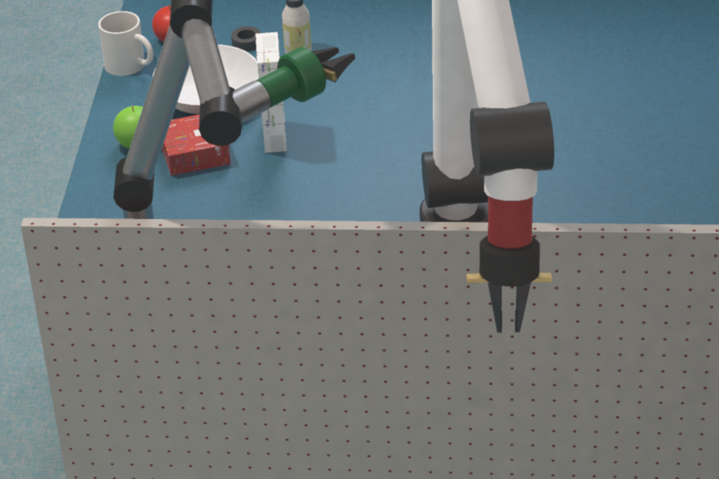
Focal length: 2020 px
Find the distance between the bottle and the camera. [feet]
About 11.5 ft.
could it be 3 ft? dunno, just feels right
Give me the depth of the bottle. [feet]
The camera is 11.5 ft from the bottle.
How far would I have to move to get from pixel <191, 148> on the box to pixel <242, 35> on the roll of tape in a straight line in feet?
That's roughly 1.3 ft.
